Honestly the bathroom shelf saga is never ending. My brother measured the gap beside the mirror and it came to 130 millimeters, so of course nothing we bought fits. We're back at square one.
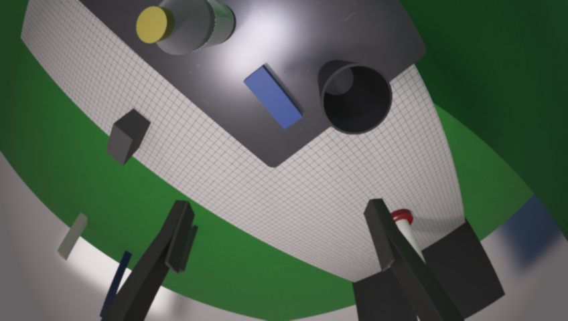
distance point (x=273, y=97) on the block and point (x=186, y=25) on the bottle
173 millimeters
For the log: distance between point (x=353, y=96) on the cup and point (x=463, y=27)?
518 millimeters
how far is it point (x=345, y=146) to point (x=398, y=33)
219 millimeters
